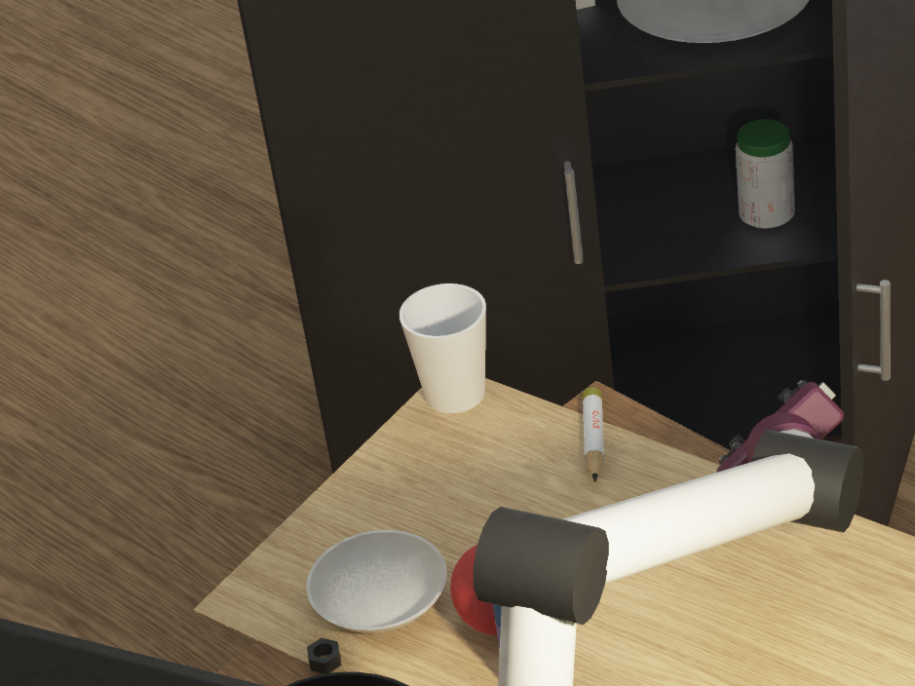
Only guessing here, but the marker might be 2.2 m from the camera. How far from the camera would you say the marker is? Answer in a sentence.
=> That's 2.15 m.
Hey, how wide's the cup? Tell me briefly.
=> Looks like 0.07 m.
